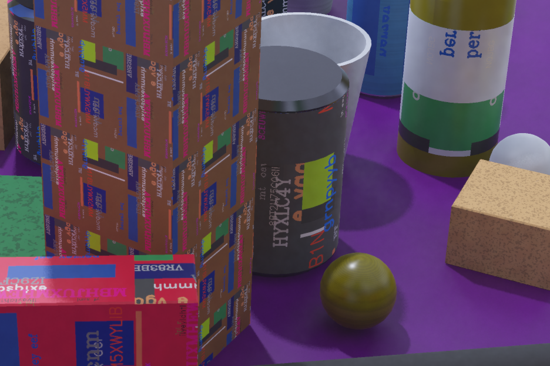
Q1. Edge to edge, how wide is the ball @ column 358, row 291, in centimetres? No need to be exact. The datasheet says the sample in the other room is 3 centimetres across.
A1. 4 centimetres.

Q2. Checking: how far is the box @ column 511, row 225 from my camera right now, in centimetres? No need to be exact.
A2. 76 centimetres.

